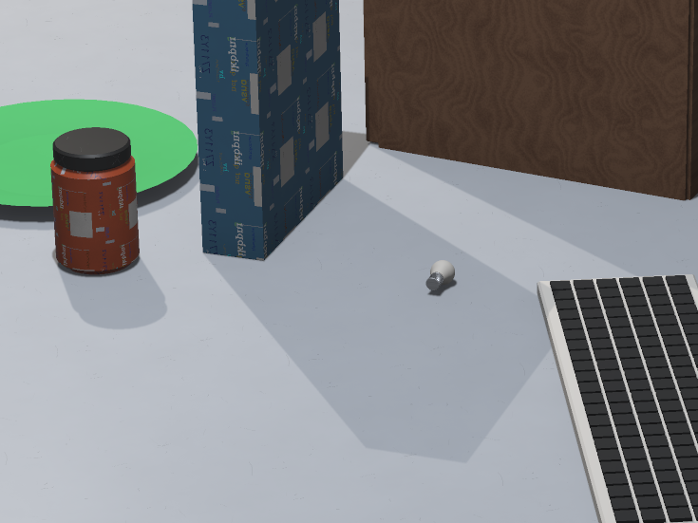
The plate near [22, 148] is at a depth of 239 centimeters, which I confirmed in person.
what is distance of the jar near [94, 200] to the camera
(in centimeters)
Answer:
Around 218 centimeters
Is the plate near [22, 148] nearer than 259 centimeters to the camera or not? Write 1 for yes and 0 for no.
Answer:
1
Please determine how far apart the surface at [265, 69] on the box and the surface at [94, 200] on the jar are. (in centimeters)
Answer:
Around 13 centimeters
